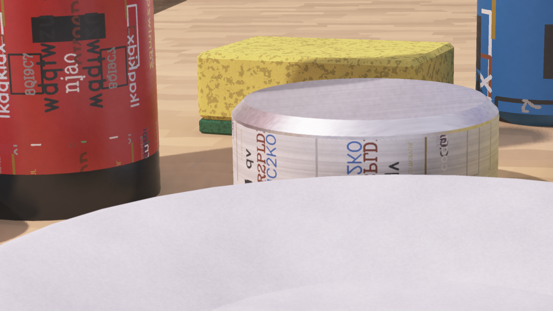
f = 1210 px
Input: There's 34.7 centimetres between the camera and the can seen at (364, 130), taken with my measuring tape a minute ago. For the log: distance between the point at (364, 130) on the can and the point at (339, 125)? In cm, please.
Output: ~0.8 centimetres
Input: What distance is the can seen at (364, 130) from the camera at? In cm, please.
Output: 34.7 centimetres
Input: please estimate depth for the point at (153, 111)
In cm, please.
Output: ~40.2 centimetres
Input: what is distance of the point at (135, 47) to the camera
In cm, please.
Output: ~38.7 centimetres
